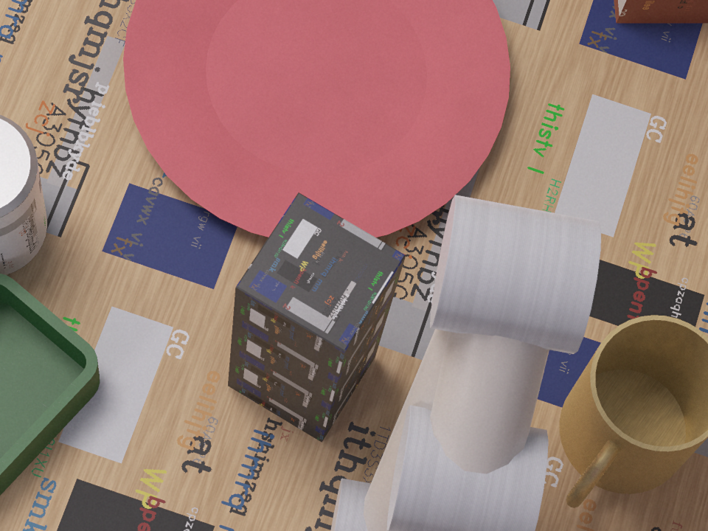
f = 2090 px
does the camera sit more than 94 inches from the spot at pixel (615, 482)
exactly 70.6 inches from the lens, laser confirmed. no
